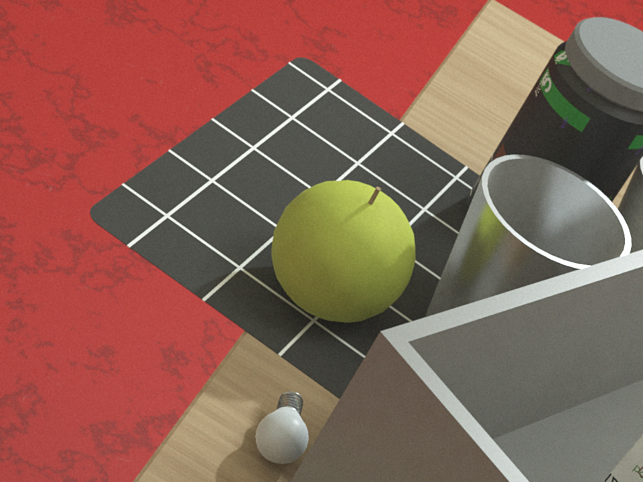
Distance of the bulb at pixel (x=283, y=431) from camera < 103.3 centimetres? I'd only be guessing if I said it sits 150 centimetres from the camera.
Yes

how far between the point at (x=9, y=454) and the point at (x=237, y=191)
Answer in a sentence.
It comes to 83.4 centimetres.

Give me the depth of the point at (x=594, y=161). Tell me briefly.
Close to 97.9 centimetres.

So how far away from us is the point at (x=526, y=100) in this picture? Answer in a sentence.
The depth is 100.4 centimetres.

